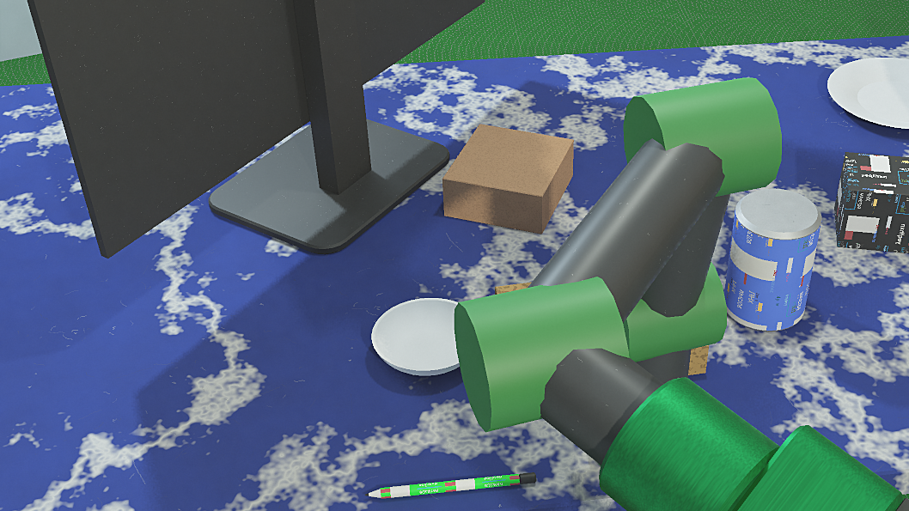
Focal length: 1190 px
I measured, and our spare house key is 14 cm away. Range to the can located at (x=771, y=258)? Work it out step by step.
Physical size ~ 12.6 cm
Edges: (757, 330), (783, 190)
Apparent size = sqrt((783 - 757)**2 + (330 - 190)**2) = 142 px
Depth = focal length * physical size / apparent size = 1190 * 12.6 / 142 = 105.6 cm
